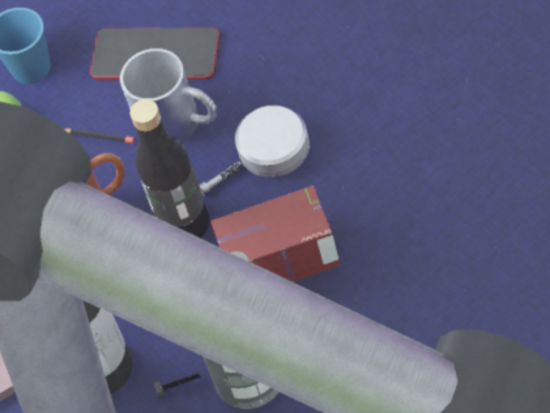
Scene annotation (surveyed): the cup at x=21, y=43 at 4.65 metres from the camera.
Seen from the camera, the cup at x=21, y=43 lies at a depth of 4.65 metres.
